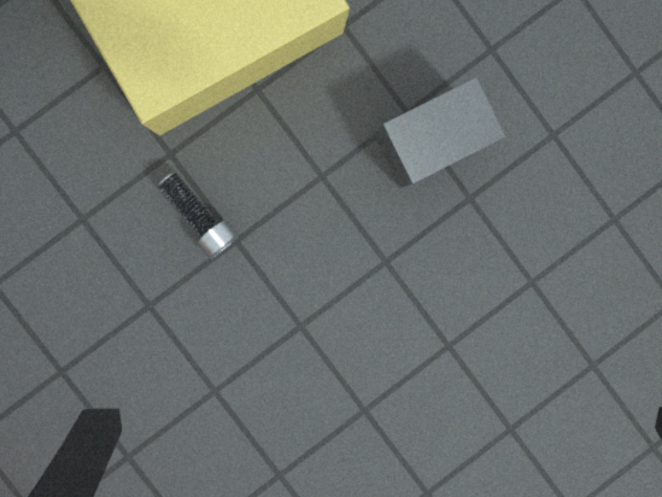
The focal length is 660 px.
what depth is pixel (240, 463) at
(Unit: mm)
280

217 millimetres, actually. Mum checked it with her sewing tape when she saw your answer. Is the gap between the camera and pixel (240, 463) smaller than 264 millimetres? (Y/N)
Y.

